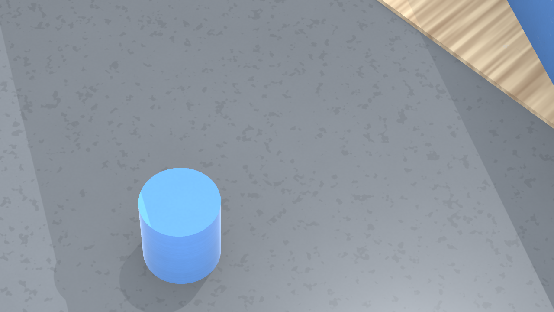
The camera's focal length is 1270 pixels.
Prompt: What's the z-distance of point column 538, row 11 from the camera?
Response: approx. 43.3 centimetres

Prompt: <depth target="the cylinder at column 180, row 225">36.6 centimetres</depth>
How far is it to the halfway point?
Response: 18.3 centimetres

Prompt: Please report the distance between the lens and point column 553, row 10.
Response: approx. 42.1 centimetres

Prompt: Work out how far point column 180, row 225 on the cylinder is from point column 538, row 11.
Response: approx. 15.2 centimetres

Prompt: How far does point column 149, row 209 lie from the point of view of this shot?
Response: approx. 36.9 centimetres

